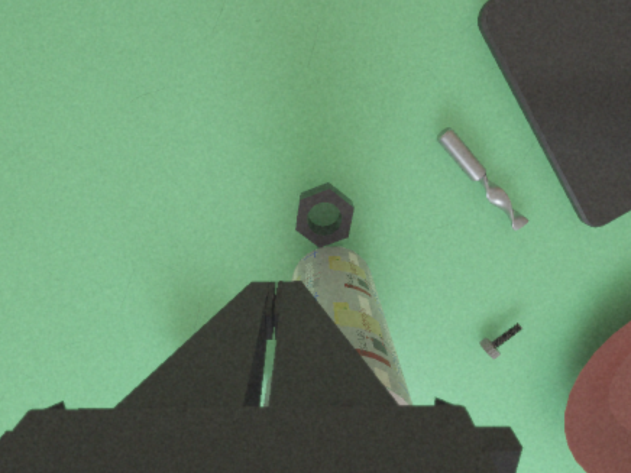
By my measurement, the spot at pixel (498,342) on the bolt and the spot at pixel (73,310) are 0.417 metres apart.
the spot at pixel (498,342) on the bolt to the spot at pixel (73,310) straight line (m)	0.417
